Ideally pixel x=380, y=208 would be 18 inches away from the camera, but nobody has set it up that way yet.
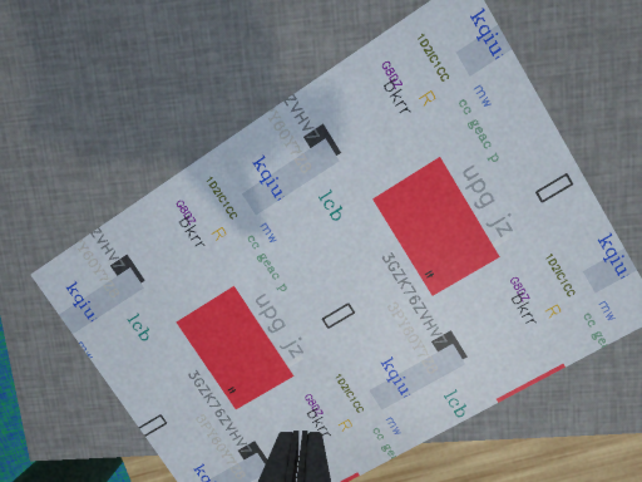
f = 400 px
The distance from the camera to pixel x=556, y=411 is 9.1 inches.
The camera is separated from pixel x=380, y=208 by 8.8 inches.
